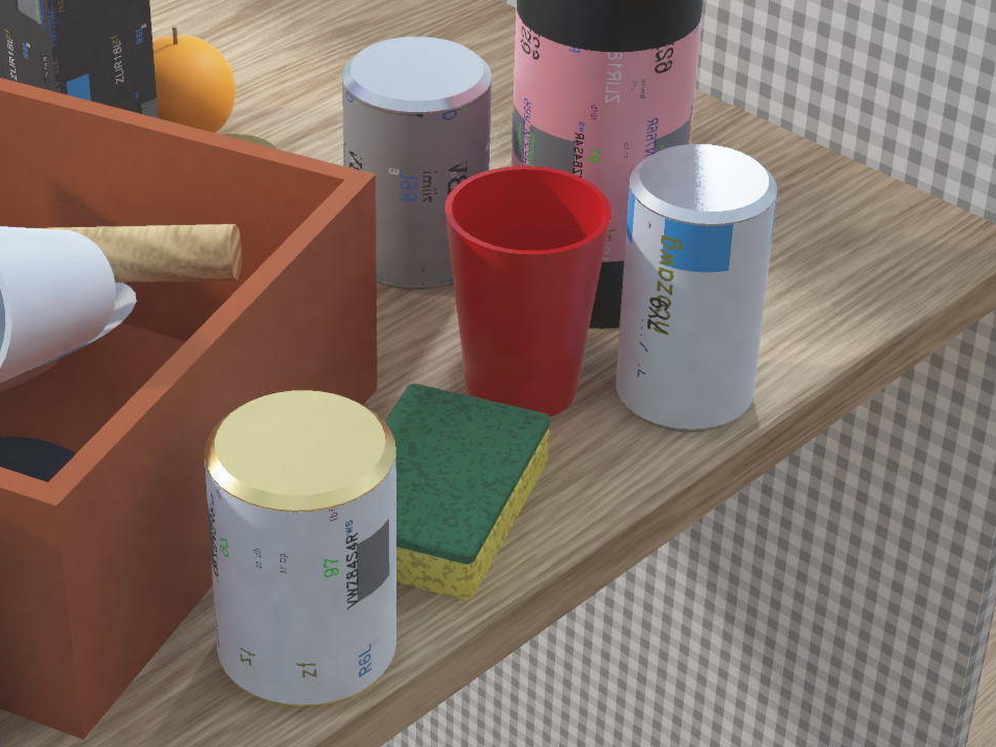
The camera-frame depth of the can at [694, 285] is 1.01 m.
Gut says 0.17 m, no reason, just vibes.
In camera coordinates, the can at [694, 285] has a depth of 1.01 m.
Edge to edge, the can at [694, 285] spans 0.06 m.
